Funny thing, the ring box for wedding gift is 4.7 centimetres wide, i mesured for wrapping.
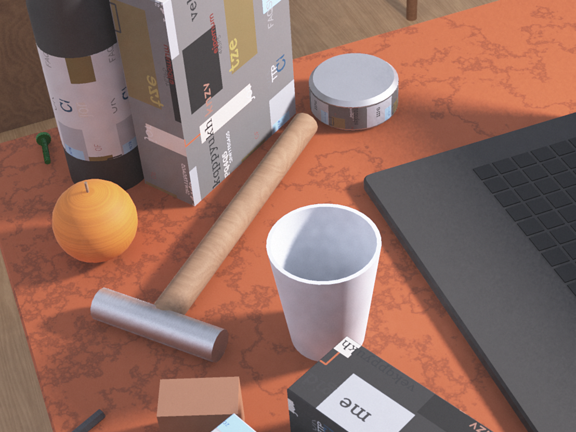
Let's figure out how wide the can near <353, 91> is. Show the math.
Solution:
Distance from the camera ≈ 99.6 cm
Endpoints: (309, 92), (397, 92)
Size in the image = 397 - 309 = 88 px
Focal length ≈ 1060 px
Actual size = distance from the camera · size in the image / focal length = 99.6 · 88 / 1060 = 8.3 cm
